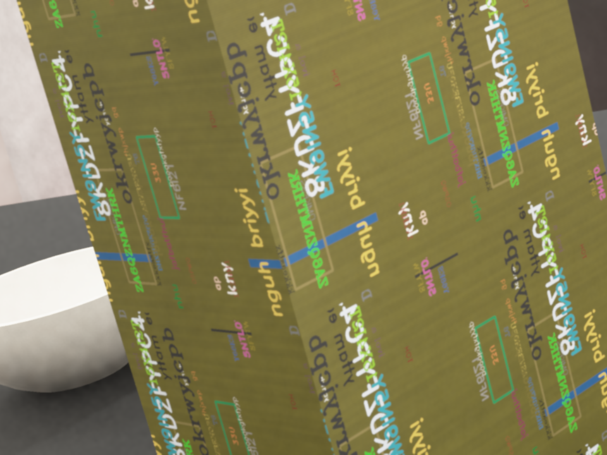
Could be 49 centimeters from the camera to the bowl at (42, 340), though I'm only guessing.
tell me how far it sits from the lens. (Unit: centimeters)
roughly 55.9 cm

